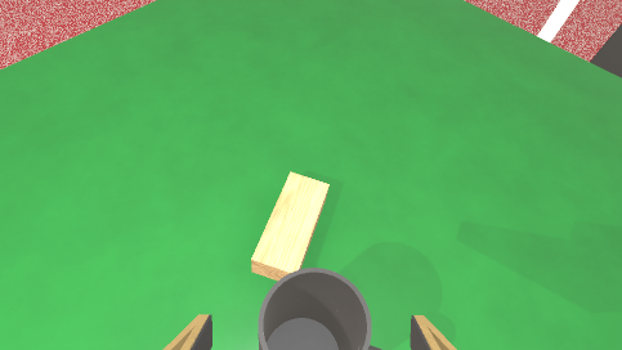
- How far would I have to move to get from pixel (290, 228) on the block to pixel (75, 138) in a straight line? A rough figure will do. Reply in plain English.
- Somewhere around 0.26 meters.
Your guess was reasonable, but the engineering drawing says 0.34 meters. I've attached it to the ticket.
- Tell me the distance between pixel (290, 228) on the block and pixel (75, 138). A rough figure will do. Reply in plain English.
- 0.34 meters
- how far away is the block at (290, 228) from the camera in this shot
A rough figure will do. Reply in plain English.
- 0.47 meters.
